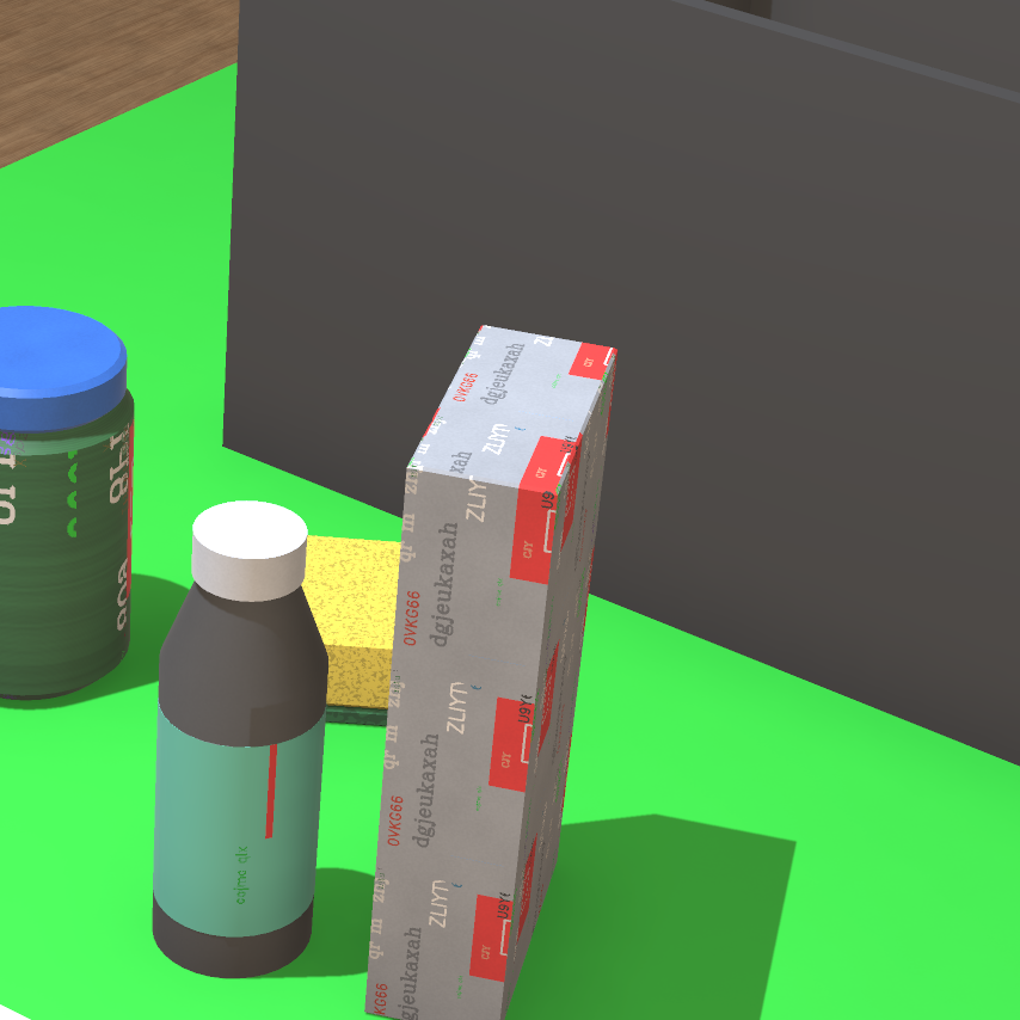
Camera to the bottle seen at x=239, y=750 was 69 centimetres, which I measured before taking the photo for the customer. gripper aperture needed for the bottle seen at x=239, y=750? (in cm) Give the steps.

Depth = 69.0 cm (from the question)
Edges: (156, 736), (322, 742)
Span in the image = sqrt((322 - 156)^2 + (742 - 736)^2) = 166 px
Focal length: about 2730 px
Physical span = depth * span in the image / focal length = 69.0 * 166 / 2730 = 4.2 cm
